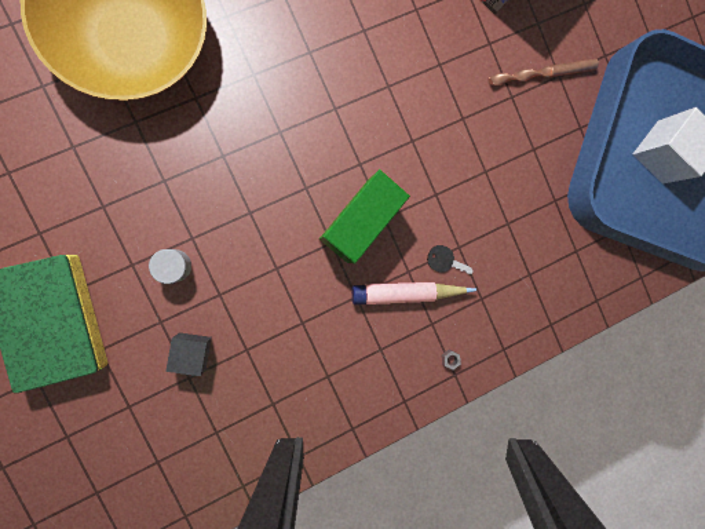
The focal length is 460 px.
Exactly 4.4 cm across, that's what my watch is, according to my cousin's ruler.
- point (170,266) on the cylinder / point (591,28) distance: 48 cm
